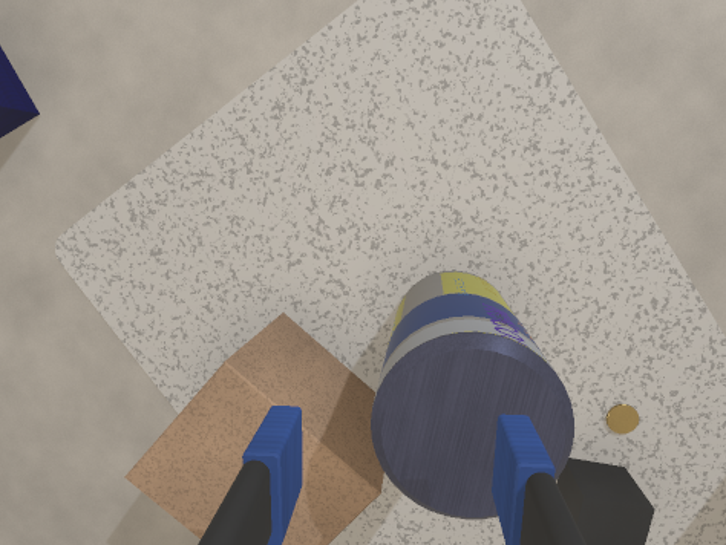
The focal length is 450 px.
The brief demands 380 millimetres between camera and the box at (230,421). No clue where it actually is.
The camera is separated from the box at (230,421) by 201 millimetres.
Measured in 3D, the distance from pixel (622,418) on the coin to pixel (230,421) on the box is 216 millimetres.
